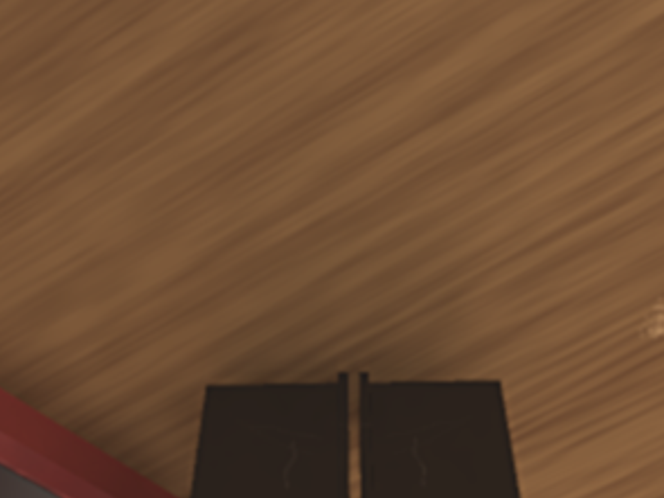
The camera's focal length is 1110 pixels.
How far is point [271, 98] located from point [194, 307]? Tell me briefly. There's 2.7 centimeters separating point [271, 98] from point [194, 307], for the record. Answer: The 3D distance between point [271, 98] and point [194, 307] comes to 2.7 centimeters.
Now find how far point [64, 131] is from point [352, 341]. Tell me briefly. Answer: Point [352, 341] and point [64, 131] are 4.1 centimeters apart.
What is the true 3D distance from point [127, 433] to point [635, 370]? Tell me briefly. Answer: The distance from point [127, 433] to point [635, 370] is 5.9 centimeters.
